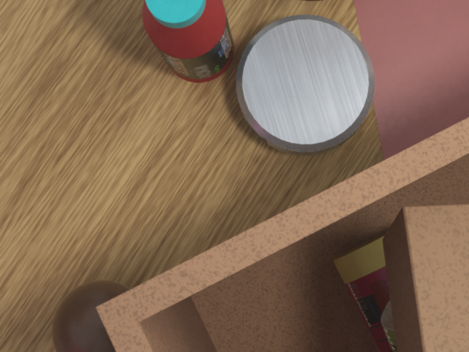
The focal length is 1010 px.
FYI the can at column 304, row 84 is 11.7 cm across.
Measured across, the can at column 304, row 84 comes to 11.7 cm.
